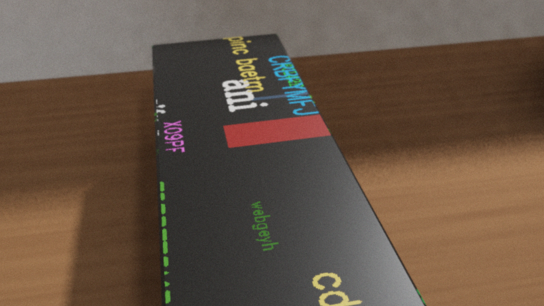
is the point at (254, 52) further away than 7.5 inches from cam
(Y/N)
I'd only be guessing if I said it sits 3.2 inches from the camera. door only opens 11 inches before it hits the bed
Y.
